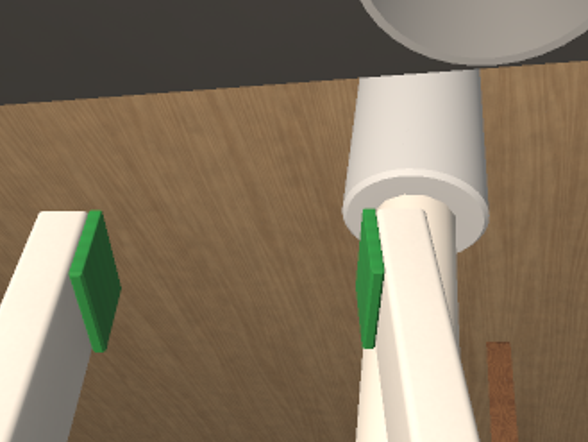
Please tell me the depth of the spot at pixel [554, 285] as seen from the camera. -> 174.4cm
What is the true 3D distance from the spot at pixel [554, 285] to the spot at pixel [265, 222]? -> 77.8cm
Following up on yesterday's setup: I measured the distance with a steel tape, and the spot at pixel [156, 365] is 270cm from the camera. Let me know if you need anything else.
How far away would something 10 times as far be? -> 2700cm
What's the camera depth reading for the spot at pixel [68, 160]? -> 173.9cm
